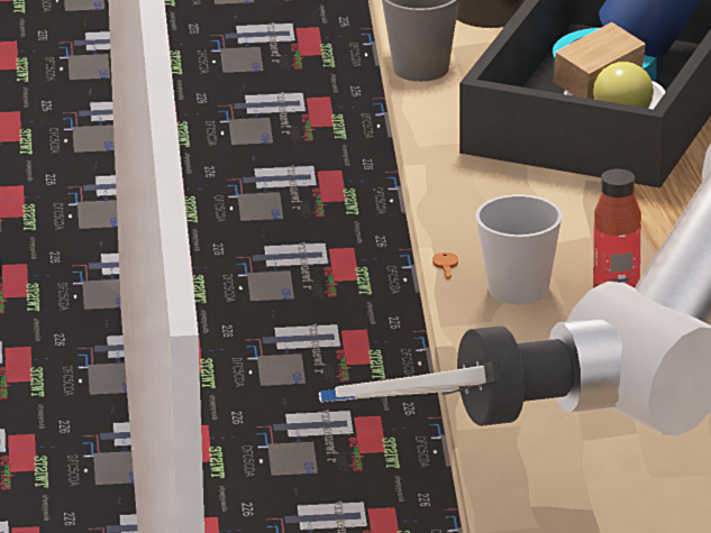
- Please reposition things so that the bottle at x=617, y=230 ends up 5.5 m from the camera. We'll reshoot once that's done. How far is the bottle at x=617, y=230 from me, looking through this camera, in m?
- The camera is separated from the bottle at x=617, y=230 by 4.63 m.
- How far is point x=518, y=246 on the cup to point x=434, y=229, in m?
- The segment joining point x=518, y=246 on the cup and point x=434, y=229 has a length of 0.18 m.
